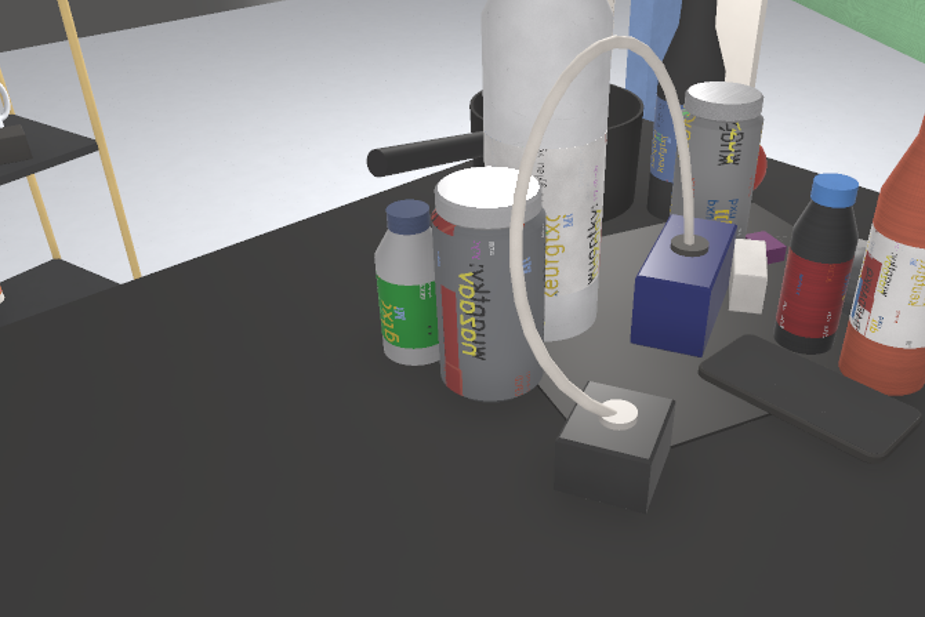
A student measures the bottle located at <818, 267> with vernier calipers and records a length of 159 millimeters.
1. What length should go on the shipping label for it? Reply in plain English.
I'll go with the given 159 millimeters.
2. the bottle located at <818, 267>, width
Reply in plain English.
53 millimeters
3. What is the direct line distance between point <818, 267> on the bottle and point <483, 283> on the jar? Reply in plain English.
I get 291 millimeters.
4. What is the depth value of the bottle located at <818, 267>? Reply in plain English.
743 millimeters.
